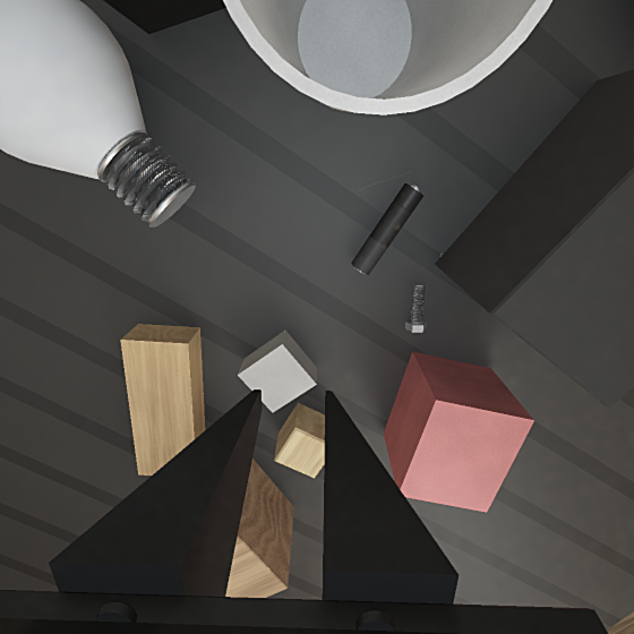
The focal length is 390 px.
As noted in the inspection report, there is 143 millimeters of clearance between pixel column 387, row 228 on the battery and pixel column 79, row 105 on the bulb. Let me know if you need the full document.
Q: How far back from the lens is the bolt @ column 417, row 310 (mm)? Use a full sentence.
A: The bolt @ column 417, row 310 has a depth from the camera of 227 millimeters.
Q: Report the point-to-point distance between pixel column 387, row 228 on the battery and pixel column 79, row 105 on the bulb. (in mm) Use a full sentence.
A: The direct distance between pixel column 387, row 228 on the battery and pixel column 79, row 105 on the bulb works out to 143 millimeters.
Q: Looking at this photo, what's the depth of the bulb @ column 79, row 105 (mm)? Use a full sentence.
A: The bulb @ column 79, row 105 sits 148 millimeters from the camera.
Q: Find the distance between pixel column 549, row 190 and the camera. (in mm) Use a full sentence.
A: Pixel column 549, row 190 sits 167 millimeters from the camera.
